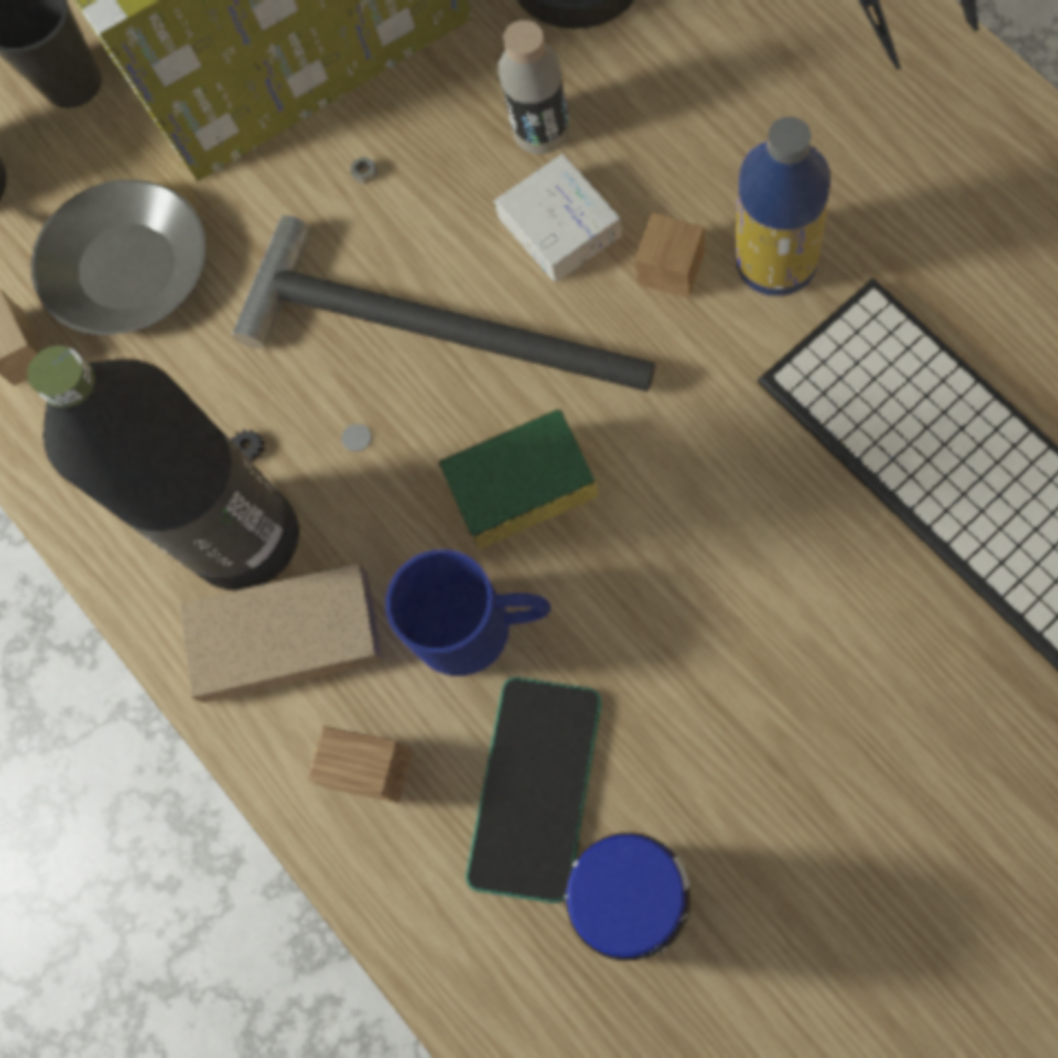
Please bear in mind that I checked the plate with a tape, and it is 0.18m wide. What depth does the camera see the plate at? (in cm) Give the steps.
True span: about 18.0 cm (your figure)
Opposite edges: (31, 256), (203, 256)
Apparent span = 203 - 31 = 172 px
Focal length: about 1330 px
Distance = focal length * true span / apparent span = 1330 * 18.0 / 172 = 139.2 cm
